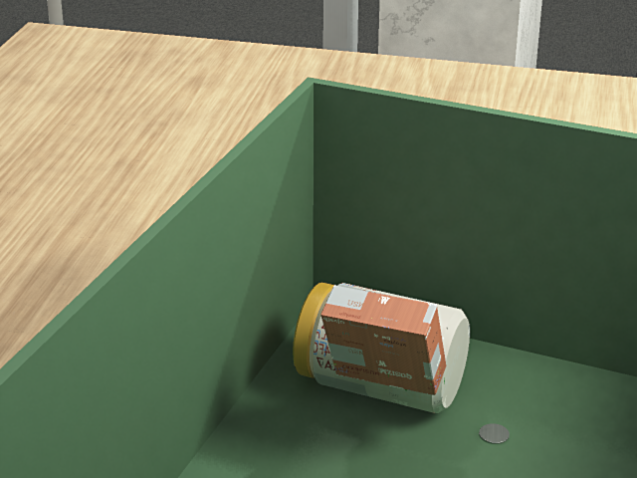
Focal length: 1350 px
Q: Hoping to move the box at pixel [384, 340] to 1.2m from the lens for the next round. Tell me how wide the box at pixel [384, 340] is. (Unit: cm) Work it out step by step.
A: Distance from the camera ≈ 100.1 cm
Edges: (325, 327), (443, 351)
Span in the image = √((443 - 325)² + (351 - 327)²) = 120 px
True span = distance from the camera · span in the image / focal length = 100.1 · 120 / 1350 = 8.9 cm
